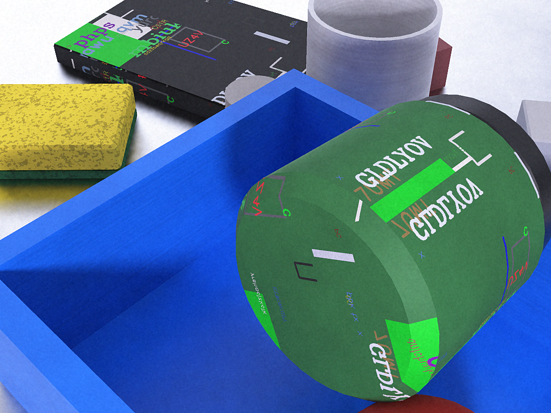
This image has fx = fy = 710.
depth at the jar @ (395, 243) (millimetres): 207
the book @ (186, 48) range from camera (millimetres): 511
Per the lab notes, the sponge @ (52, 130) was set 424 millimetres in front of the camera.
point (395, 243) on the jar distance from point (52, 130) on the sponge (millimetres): 280
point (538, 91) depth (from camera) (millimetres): 495
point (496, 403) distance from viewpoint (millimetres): 313
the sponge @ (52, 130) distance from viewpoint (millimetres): 424
